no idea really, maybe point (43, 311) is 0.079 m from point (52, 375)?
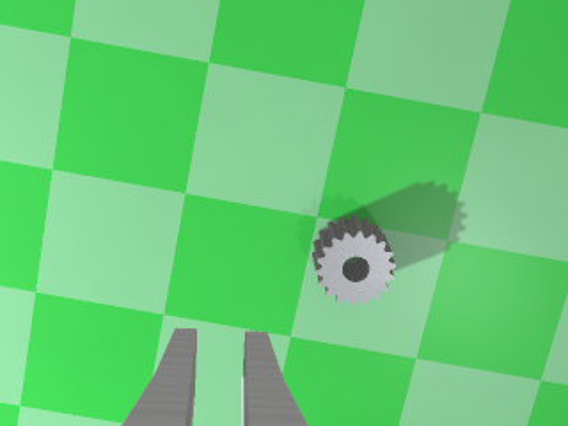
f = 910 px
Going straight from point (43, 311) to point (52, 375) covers 0.024 m.
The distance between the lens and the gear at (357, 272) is 0.298 m.
